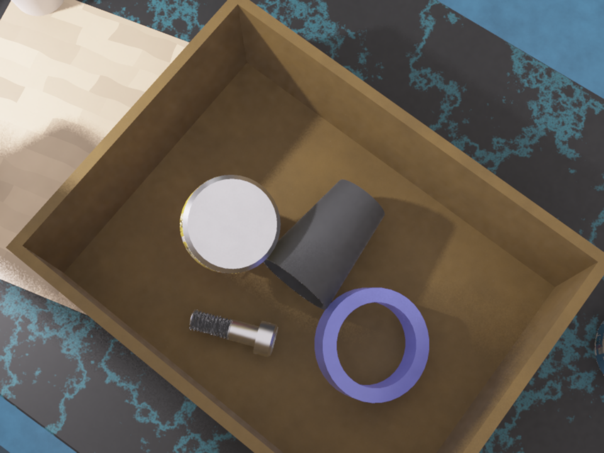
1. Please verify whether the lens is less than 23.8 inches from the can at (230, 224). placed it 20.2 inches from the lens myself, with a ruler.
Yes.
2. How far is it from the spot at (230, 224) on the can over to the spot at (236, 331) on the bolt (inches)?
3.2
